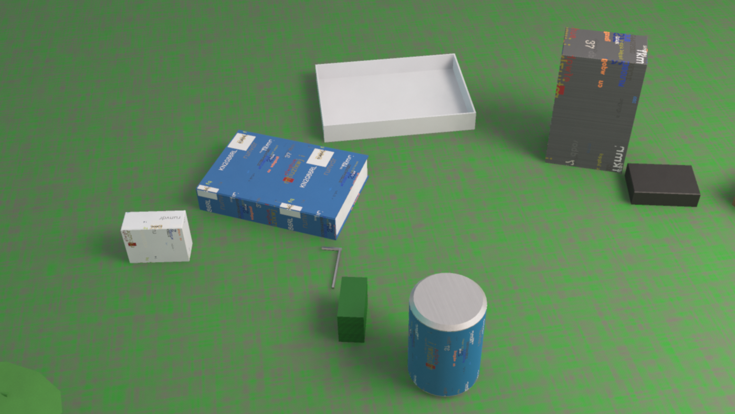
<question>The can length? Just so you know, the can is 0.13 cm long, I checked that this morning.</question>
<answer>About 12.6 cm, going by the photo. Is 0.13 cm a typo?</answer>
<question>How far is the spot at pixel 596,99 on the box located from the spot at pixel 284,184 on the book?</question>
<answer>roughly 39.7 cm</answer>
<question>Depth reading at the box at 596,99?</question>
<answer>roughly 105.7 cm</answer>
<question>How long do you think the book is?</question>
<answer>roughly 18.8 cm</answer>
